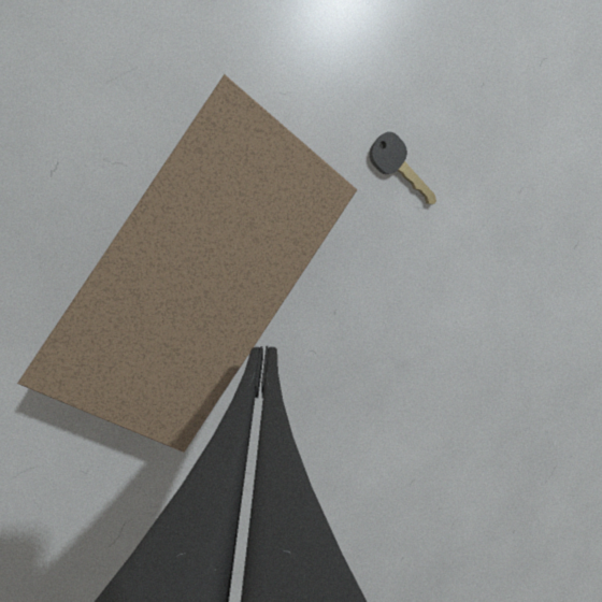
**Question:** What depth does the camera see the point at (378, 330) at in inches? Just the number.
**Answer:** 7.7

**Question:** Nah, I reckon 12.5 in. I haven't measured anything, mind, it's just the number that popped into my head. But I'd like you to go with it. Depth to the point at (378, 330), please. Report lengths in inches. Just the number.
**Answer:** 7.7

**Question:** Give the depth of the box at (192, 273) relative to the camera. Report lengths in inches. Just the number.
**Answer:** 5.2

